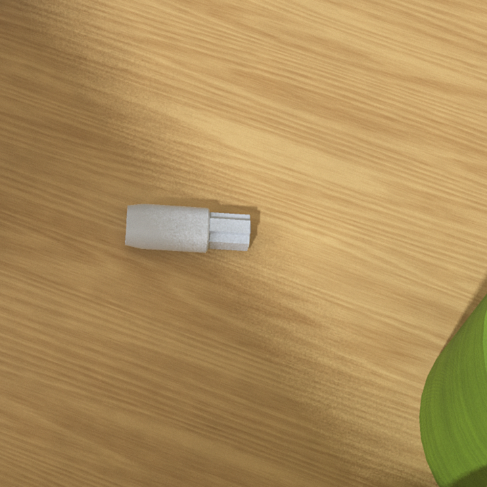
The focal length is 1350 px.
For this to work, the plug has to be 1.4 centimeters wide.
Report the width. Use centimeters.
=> 1.6 centimeters
